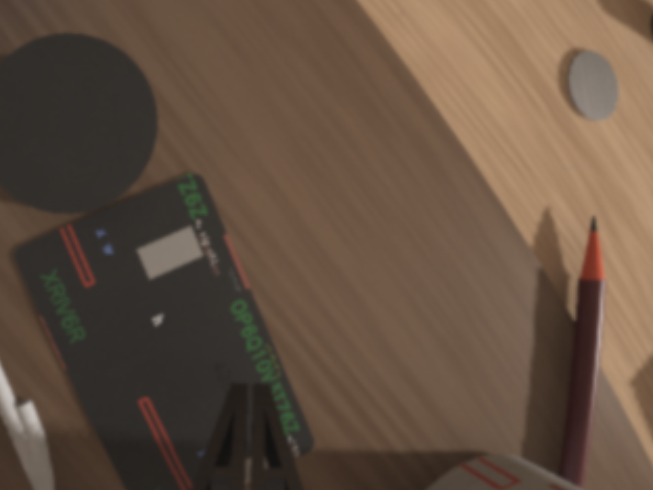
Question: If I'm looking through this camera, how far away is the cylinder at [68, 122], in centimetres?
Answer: Roughly 12.3 centimeters.

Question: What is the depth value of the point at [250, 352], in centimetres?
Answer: Roughly 17.8 centimeters.

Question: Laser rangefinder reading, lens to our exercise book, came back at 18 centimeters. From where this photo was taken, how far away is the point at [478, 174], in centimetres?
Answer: Roughly 20.1 centimeters.

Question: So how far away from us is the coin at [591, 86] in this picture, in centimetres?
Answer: Roughly 21.8 centimeters.

